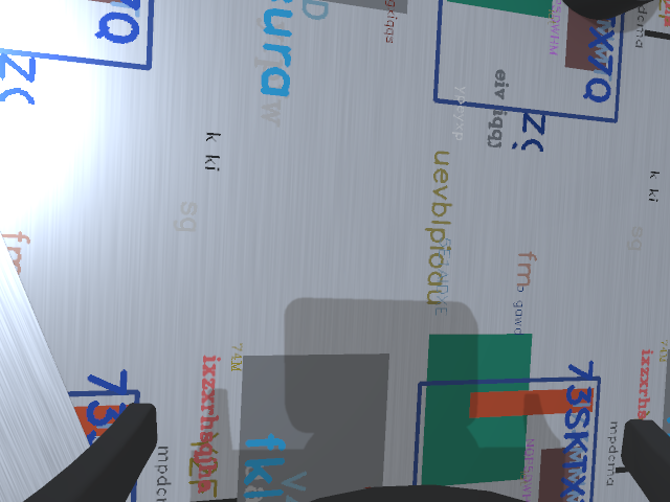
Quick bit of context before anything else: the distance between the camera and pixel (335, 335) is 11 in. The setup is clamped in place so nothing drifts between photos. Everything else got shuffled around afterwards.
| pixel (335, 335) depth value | 11 in |
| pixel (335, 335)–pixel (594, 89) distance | 7 in |
